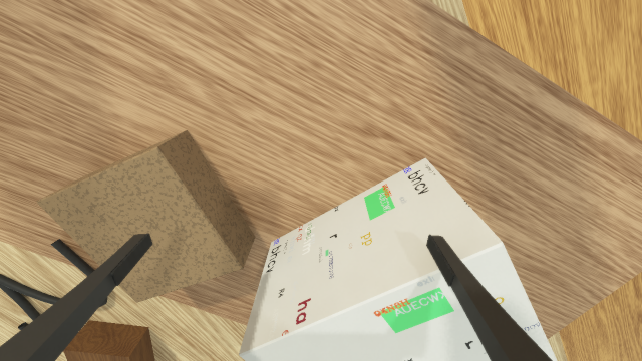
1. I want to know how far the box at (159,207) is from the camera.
~155 millimetres
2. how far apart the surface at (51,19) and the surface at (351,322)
~219 millimetres
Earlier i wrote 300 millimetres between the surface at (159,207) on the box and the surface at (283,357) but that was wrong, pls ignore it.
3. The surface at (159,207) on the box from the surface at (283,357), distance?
~105 millimetres
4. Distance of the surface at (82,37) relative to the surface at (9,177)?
~121 millimetres
